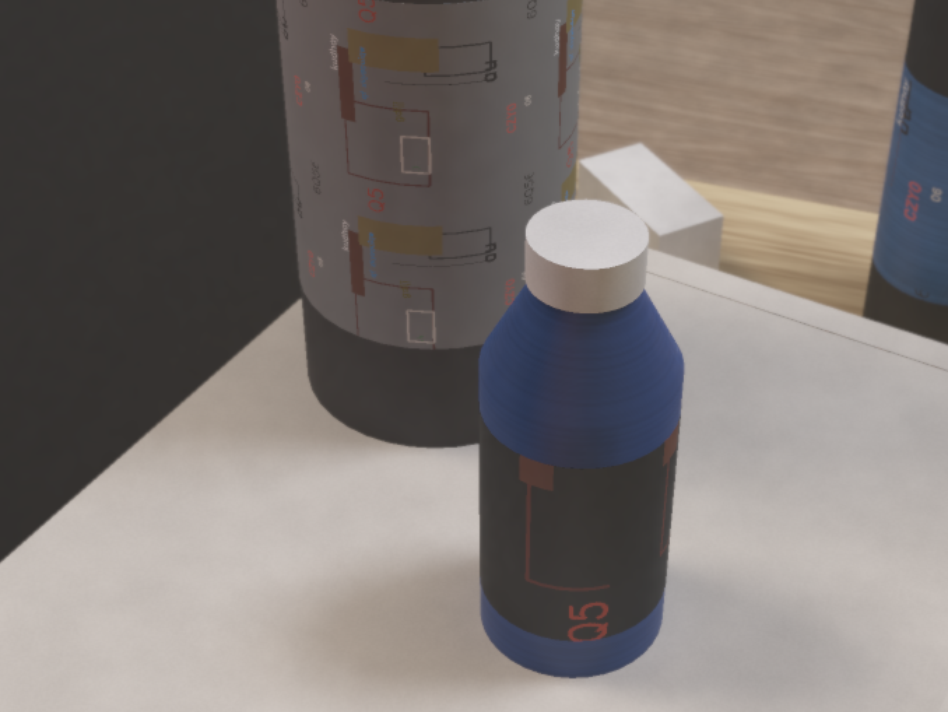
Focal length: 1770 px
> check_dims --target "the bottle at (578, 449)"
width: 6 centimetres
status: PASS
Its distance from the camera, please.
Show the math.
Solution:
True size = 6.0 cm (as stated)
Endpoints: (478, 439), (677, 439)
Size in the image = 677 - 478 = 199 px
Distance = focal length * true size / size in the image = 1770 * 6.0 / 199 = 53.4 cm
